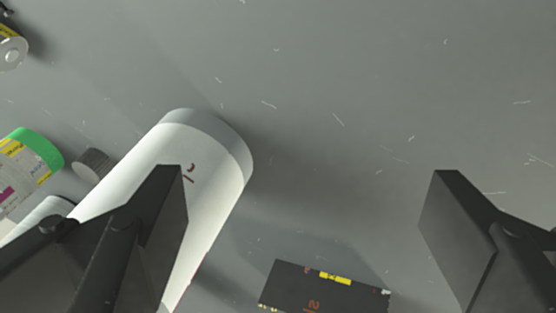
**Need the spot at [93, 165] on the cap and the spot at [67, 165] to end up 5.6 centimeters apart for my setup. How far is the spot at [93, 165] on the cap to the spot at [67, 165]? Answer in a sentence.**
The 3D distance between the spot at [93, 165] on the cap and the spot at [67, 165] comes to 7 centimeters.

